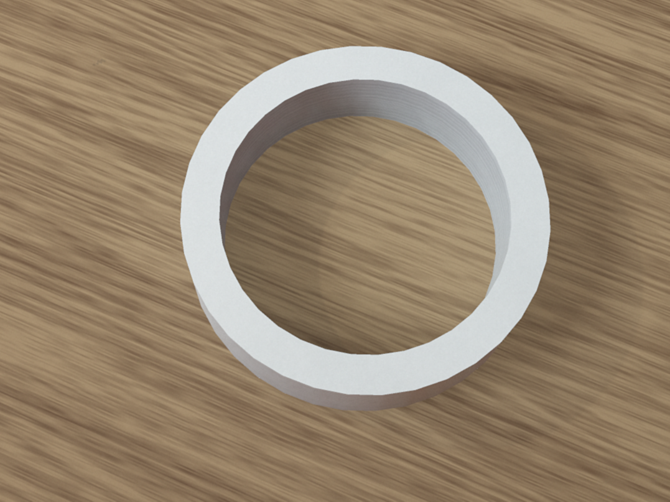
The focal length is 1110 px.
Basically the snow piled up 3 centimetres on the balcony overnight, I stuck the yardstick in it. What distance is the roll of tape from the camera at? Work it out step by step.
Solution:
Actual span ≈ 9.6 cm
Endpoints: (193, 282), (541, 170)
Span in the image = √((541 − 193)² + (282 − 170)²) = 366 px
Distance = focal length × actual span / span in the image = 1110 × 9.6 / 366 = 29.1 cm
